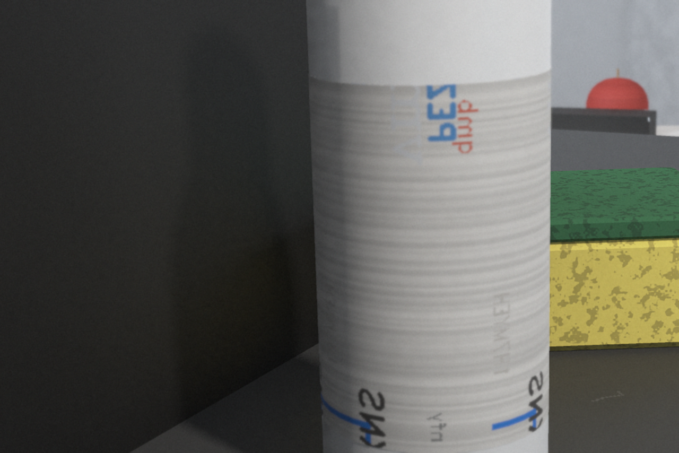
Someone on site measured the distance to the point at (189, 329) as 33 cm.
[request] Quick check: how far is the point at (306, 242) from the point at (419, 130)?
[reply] 12.9 cm.
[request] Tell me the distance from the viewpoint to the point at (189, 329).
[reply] 33 cm.
